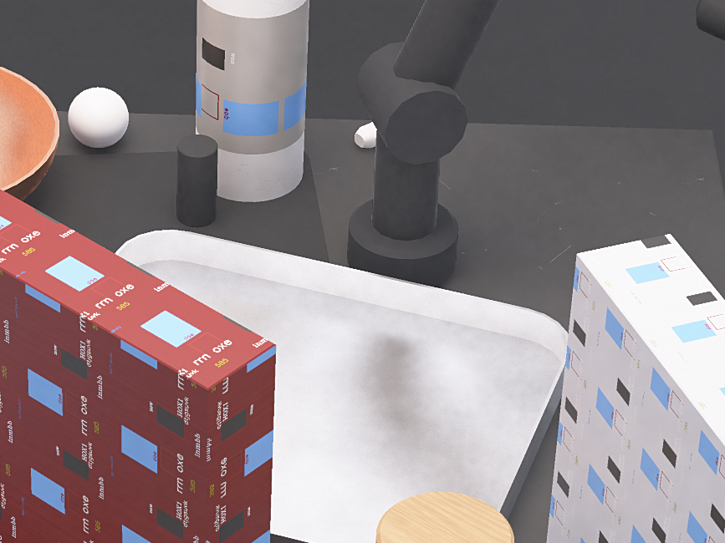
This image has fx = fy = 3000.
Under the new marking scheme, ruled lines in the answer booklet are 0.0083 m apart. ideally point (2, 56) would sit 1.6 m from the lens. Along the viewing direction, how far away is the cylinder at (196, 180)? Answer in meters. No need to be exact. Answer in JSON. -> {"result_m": 2}
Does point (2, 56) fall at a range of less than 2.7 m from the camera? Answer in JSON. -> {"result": false}
